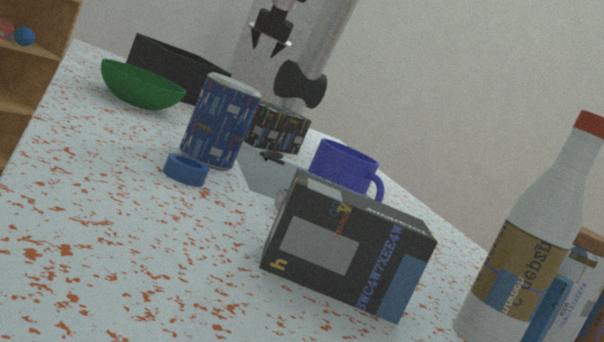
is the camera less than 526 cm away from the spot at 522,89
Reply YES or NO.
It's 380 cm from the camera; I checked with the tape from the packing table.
YES
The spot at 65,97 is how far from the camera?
82 cm
